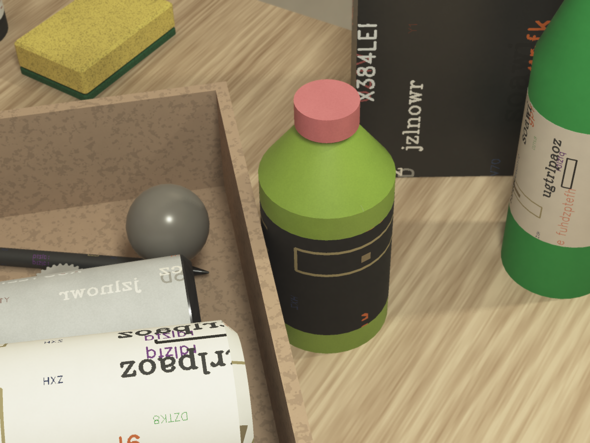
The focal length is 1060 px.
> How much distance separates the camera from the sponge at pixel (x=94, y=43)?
711 millimetres
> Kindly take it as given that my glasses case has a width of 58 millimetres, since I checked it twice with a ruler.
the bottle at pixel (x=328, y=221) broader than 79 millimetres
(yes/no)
no
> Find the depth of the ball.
527 millimetres
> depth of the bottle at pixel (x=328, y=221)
487 millimetres
